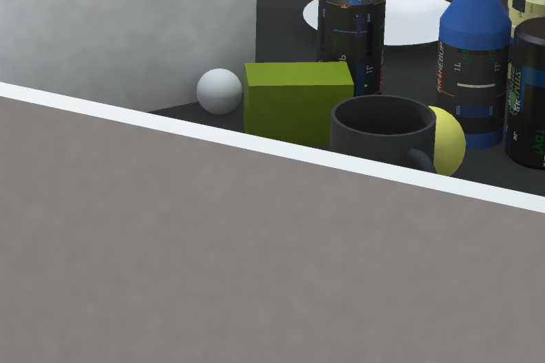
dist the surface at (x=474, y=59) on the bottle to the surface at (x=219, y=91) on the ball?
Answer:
around 0.24 metres
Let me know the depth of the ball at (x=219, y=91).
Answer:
around 1.63 metres
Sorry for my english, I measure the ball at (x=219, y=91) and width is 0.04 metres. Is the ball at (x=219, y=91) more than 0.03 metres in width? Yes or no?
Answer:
yes
